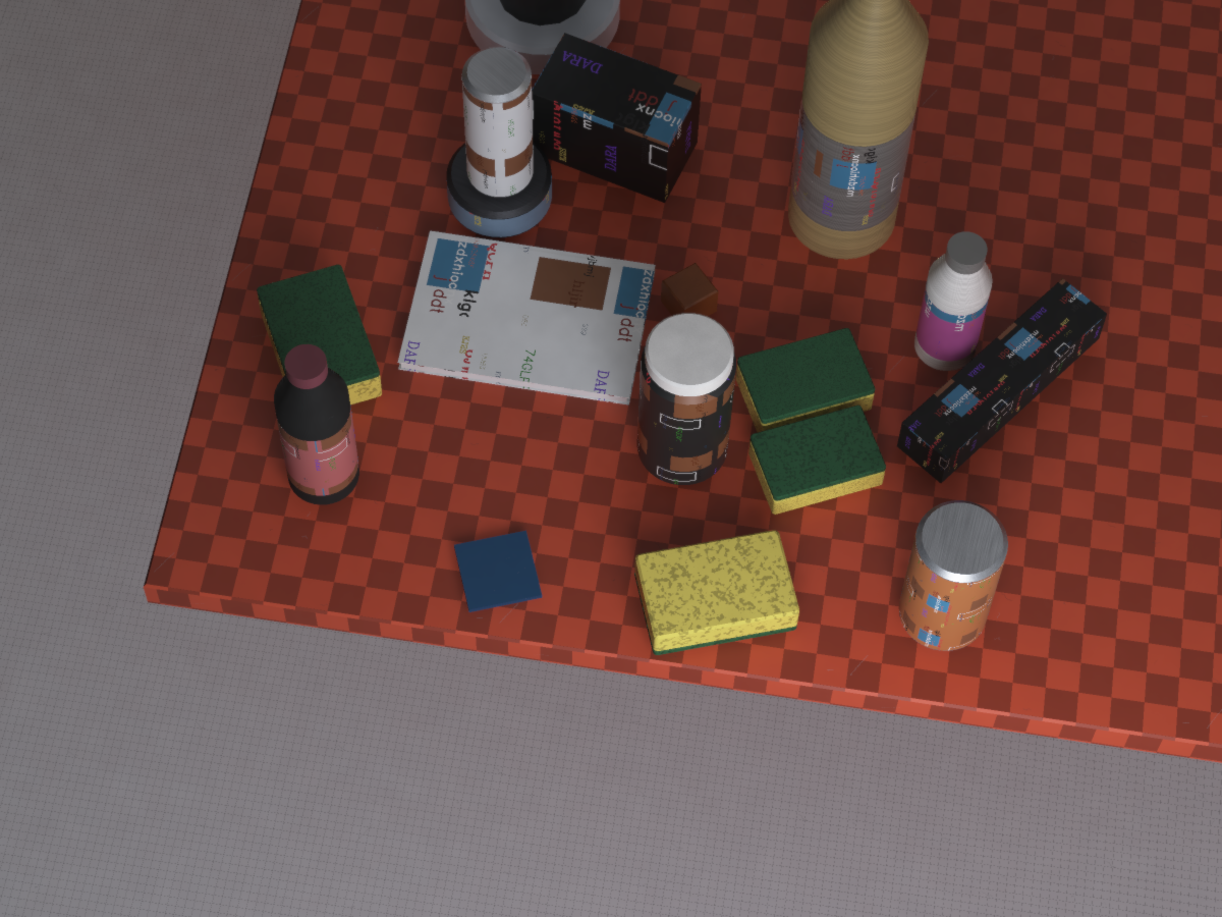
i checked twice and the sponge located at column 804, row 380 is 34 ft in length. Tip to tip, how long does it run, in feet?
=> About 0.3 ft, going by the photo. Is 34 ft a typo?
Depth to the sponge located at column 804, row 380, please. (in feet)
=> Around 7 ft.
